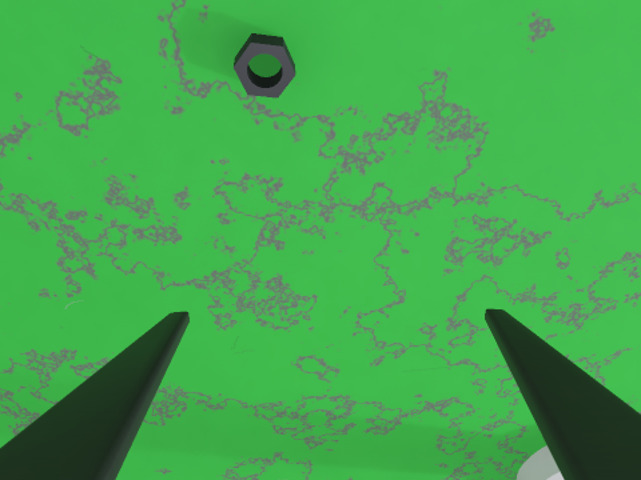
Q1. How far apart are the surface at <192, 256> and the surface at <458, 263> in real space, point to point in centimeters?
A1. 10.8cm.

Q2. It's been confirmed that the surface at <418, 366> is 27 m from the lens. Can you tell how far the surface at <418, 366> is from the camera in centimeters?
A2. 27 m can't be right. It looks like about 27.1cm.

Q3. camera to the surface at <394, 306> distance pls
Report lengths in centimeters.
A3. 24.3cm.

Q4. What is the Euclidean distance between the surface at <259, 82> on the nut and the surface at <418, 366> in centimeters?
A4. 16.4cm.

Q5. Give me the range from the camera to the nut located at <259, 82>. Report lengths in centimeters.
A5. 17cm.

